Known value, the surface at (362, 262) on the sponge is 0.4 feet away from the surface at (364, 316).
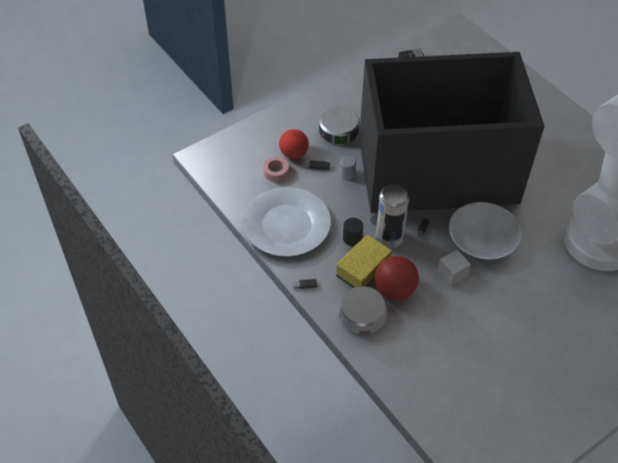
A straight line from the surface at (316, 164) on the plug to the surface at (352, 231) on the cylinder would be 0.7 feet long.
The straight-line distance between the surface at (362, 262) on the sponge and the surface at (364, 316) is 0.4 feet.
